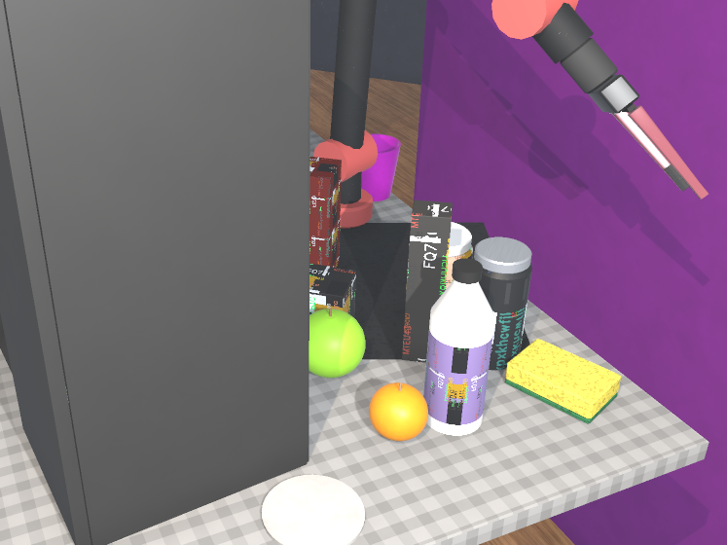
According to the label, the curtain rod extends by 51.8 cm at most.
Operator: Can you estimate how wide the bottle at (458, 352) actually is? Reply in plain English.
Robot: That'd be about 6.4 cm.
